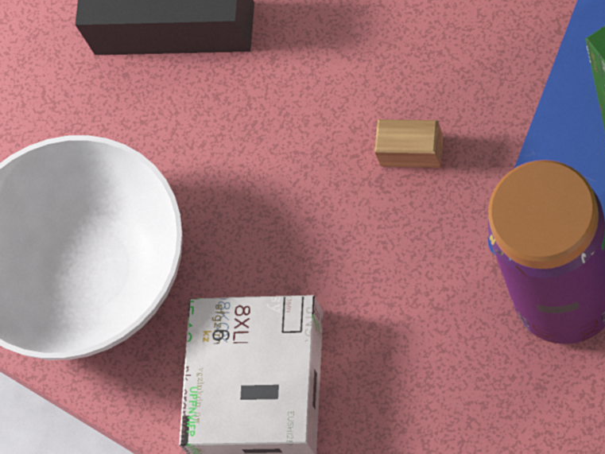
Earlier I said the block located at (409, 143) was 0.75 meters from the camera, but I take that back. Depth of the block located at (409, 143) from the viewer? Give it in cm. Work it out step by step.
Real span ≈ 3.9 cm
Endpoints: (375, 142), (442, 144)
Apparent span = √((442 - 375)² + (144 - 142)²) = 67 px
Focal length ≈ 2410 px
Depth = focal length · real span / apparent span = 2410 · 3.9 / 67 = 140.3 cm
